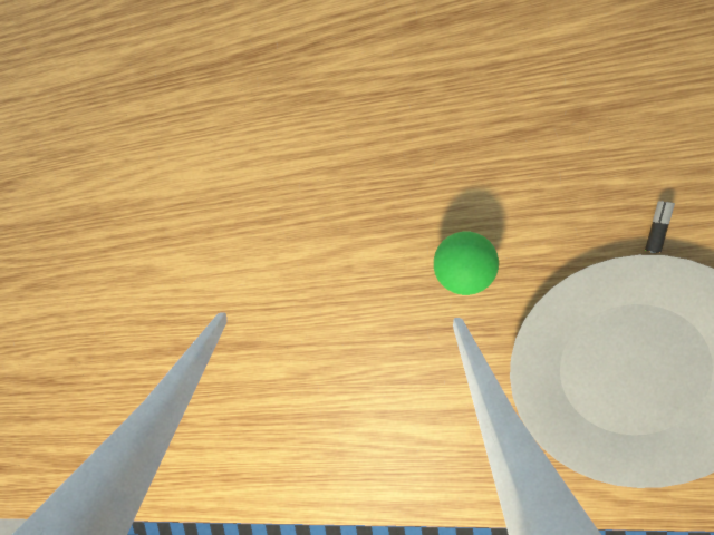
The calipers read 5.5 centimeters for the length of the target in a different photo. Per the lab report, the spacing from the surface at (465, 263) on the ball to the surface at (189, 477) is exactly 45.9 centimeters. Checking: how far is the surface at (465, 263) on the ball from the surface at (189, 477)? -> 45.9 centimeters
